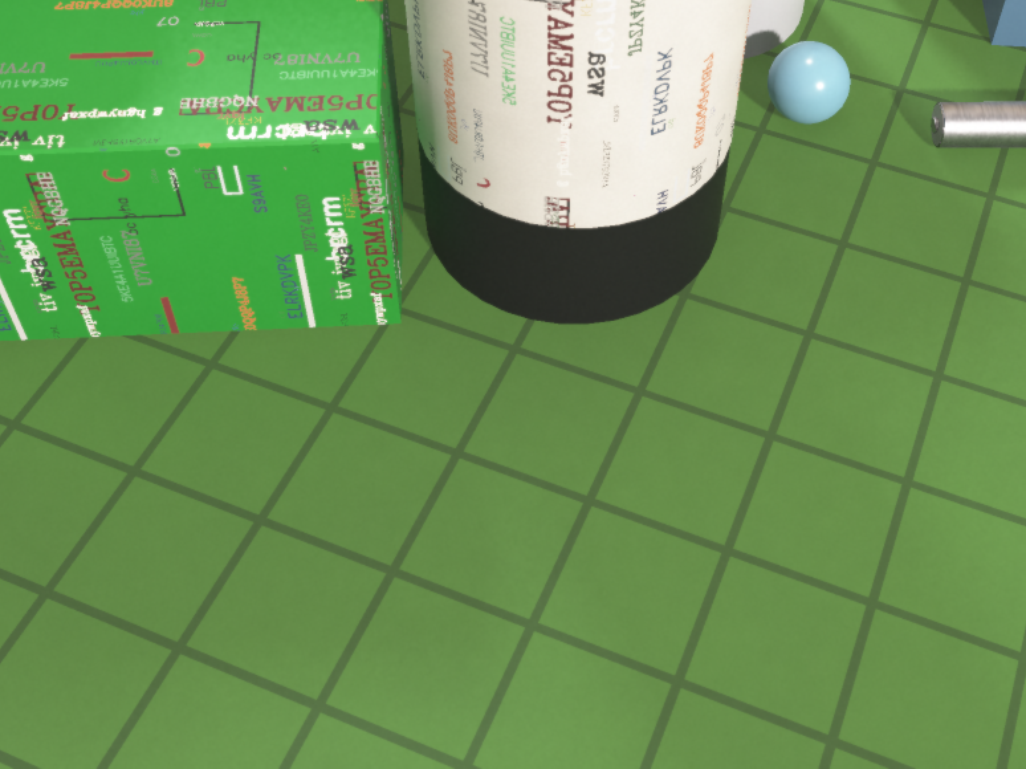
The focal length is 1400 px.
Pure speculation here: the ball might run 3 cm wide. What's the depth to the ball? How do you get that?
True size ≈ 2.5 cm
Edge pixels: (768, 82), (849, 82)
Size in the image = 849 − 768 = 81 px
Depth = focal length × true size / size in the image = 1400 × 2.5 / 81 = 43.2 cm
